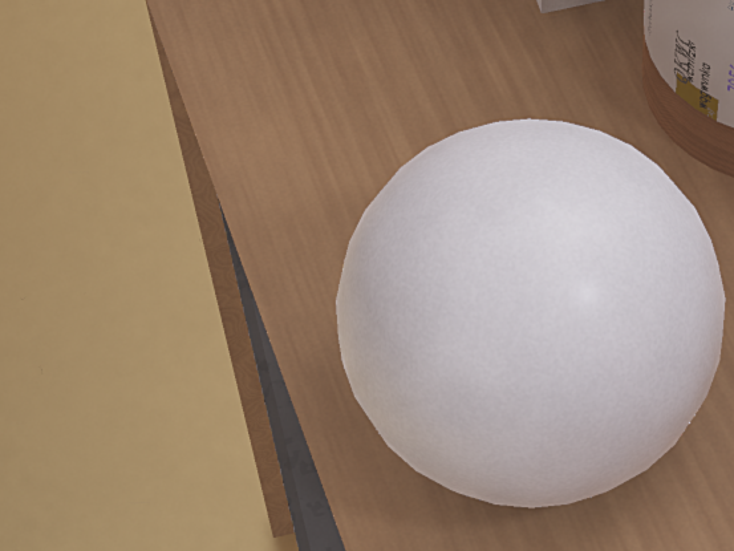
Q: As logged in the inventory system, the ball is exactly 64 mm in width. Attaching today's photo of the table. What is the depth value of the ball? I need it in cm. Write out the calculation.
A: Actual size ≈ 6.4 cm, as given
Endpoints: (337, 313), (724, 313)
Size in the image = 724 − 337 = 387 px
Focal length ≈ 2060 px
Depth = focal length × actual size ÷ size in the image = 2060 × 6.4 ÷ 387 = 34.1 cm
